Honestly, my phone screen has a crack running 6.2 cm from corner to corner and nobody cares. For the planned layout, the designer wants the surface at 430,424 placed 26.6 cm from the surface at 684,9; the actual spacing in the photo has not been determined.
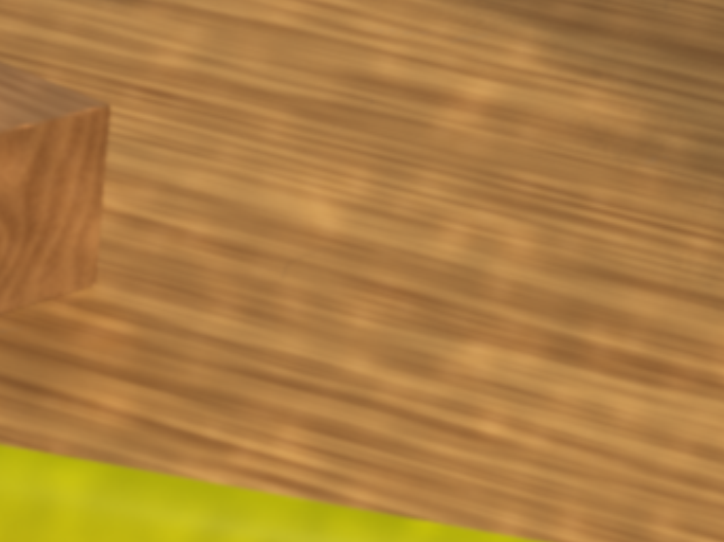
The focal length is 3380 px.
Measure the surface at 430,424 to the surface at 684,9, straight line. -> 23.7 cm
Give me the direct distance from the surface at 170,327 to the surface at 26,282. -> 2.3 cm
